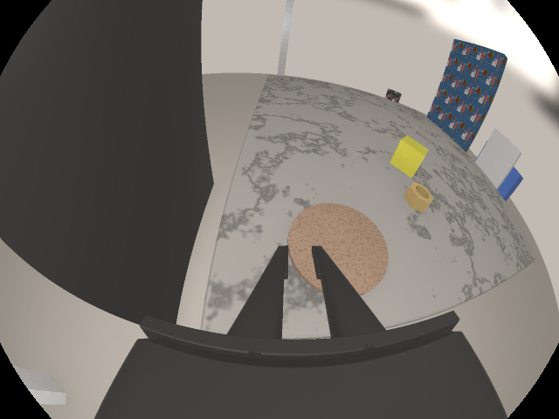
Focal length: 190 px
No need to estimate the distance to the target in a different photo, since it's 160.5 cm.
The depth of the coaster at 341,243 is 14.3 cm.
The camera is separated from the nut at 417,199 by 17.6 cm.
